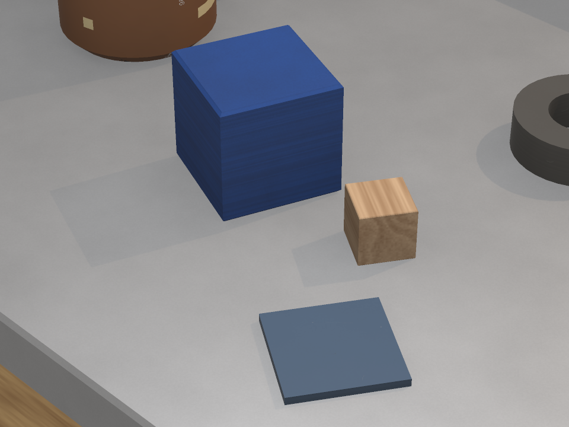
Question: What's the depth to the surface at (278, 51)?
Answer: Around 67.5 centimeters.

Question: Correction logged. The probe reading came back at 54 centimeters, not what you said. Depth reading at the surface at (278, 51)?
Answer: Depth: 54 centimeters.

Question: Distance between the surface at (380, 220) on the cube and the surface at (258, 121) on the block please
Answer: I get 5.2 centimeters.

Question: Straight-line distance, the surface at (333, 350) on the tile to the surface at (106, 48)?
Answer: 18.8 centimeters

